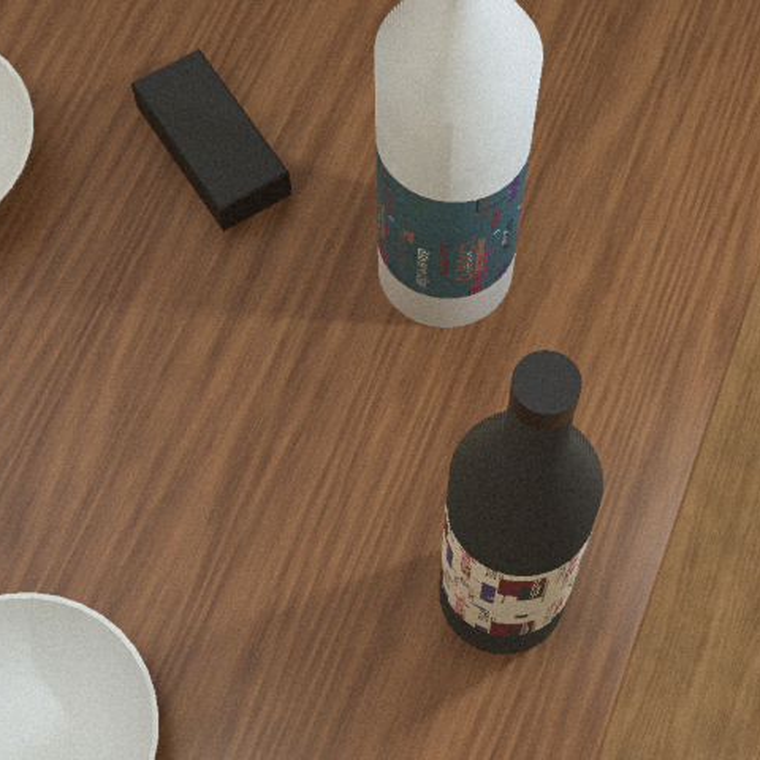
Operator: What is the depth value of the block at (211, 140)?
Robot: 1039 millimeters.
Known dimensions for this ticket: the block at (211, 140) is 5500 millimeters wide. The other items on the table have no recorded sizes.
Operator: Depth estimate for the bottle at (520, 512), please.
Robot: 742 millimeters.
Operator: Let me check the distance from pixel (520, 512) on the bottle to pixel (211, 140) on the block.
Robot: 413 millimeters.
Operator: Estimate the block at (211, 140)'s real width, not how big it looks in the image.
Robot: About 57 millimeters, going by the photo. Is 5500 millimeters a typo?
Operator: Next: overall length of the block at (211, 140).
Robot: 120 millimeters.
